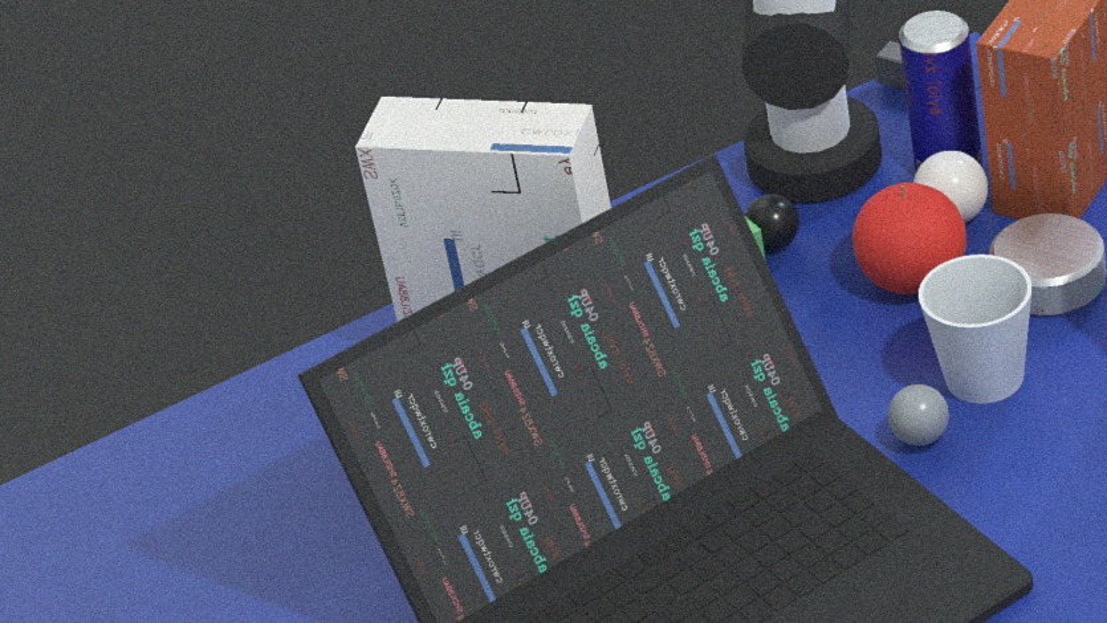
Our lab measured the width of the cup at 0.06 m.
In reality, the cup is 0.06 m wide.
